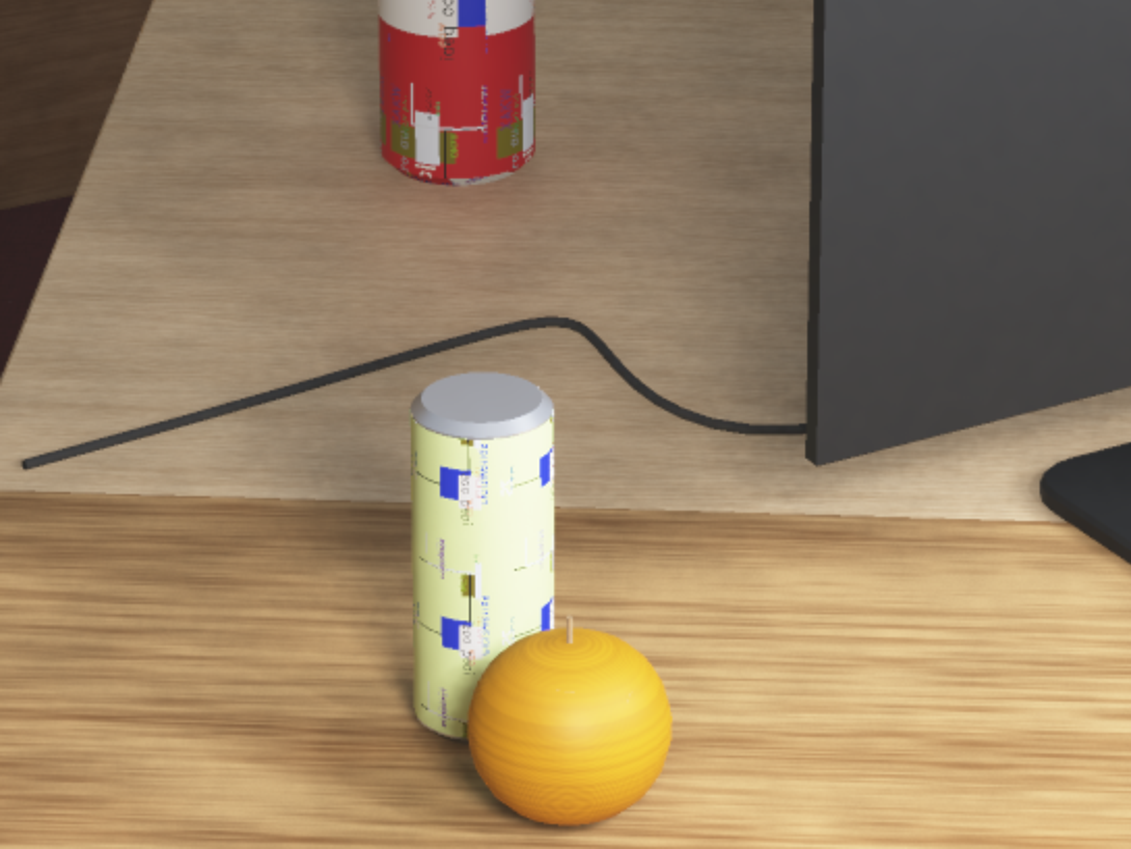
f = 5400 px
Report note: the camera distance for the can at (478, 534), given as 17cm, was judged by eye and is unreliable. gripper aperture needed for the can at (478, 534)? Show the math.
Distance from the camera: about 201.4 cm
Opposite edges: (414, 558), (553, 558)
Size in pixels = 553 - 414 = 139 px
Real size = distance from the camera * size in pixels / focal length = 201.4 * 139 / 5400 = 5.2 cm
